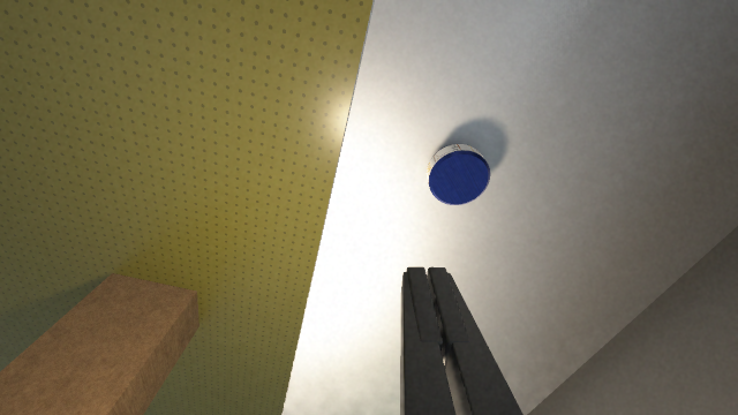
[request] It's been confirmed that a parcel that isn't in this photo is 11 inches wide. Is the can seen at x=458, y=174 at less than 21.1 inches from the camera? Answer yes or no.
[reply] Yes
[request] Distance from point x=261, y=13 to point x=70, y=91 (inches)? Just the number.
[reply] 36.9
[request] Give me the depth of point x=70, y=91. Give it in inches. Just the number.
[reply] 50.2
